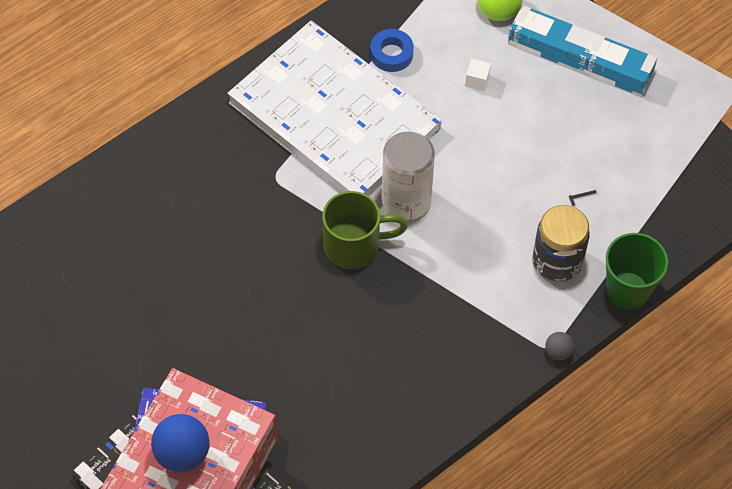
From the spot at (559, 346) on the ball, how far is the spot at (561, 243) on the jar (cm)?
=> 13 centimeters
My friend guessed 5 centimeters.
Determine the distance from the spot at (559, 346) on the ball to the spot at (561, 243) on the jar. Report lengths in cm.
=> 13 centimeters
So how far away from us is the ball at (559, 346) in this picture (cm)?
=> 224 centimeters
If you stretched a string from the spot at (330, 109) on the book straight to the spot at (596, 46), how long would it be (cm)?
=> 38 centimeters
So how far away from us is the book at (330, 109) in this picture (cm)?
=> 242 centimeters
